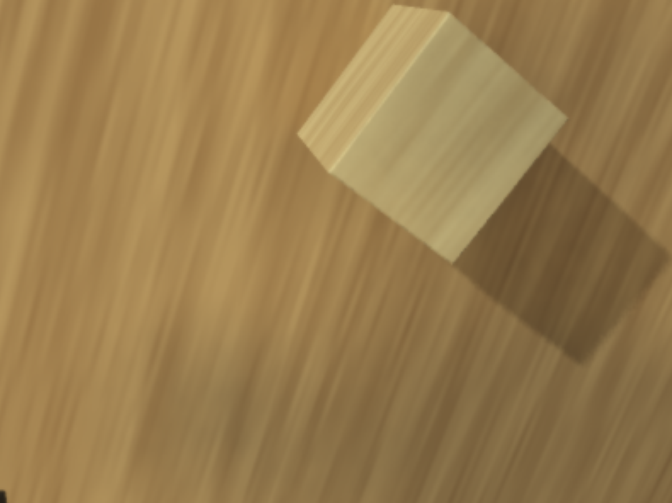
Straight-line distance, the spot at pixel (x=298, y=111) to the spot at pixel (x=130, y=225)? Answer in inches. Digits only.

1.6

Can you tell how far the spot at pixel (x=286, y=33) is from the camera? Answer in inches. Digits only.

6.9

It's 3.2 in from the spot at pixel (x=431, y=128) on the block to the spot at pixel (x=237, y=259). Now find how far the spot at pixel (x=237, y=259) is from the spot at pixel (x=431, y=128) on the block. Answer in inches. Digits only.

3.2

